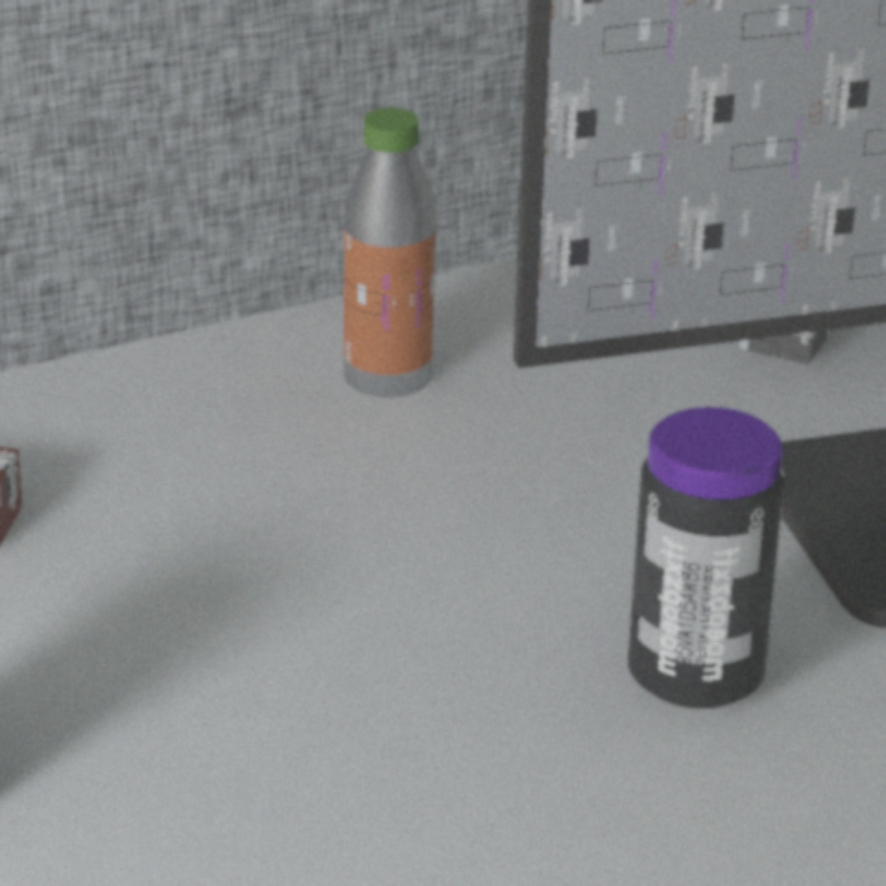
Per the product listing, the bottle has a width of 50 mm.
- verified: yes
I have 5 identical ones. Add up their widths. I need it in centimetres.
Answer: 25 centimeters
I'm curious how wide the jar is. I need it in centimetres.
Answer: 7 centimeters
